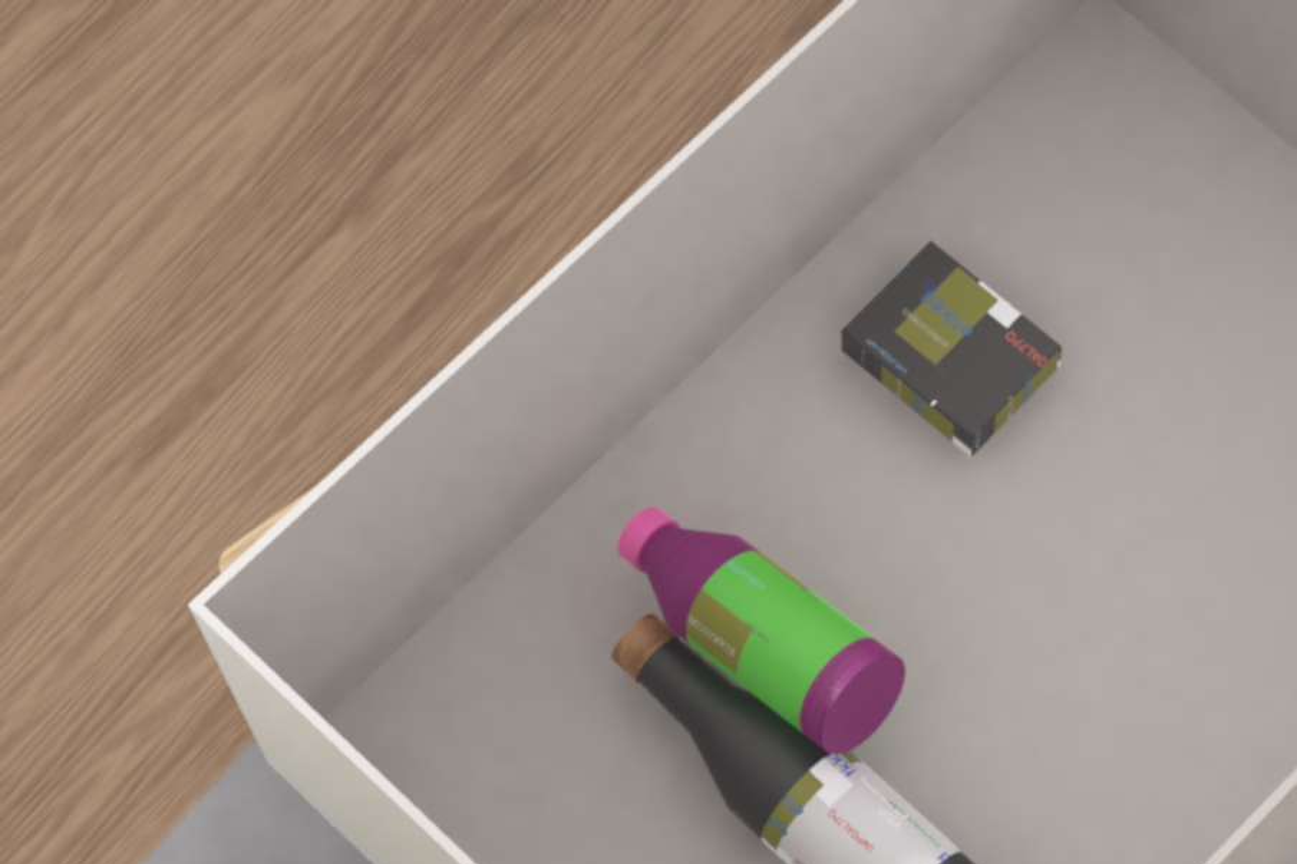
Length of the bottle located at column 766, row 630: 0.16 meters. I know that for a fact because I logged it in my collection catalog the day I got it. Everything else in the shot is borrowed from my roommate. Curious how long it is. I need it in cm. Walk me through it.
Real size = 16.0 cm (from the question)
So the length is 16.0 cm.
